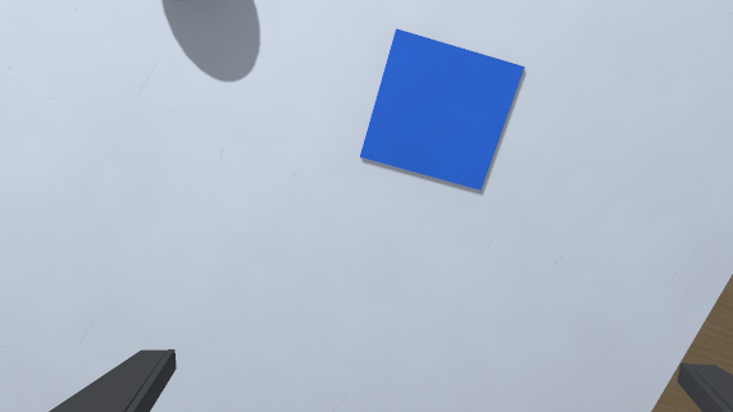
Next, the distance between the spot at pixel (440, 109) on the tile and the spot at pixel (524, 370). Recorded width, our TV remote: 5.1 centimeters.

16.7 centimeters

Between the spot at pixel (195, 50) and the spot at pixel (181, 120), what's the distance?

3.7 centimeters

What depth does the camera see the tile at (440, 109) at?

30.6 centimeters

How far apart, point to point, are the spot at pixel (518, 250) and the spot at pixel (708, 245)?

10.6 centimeters

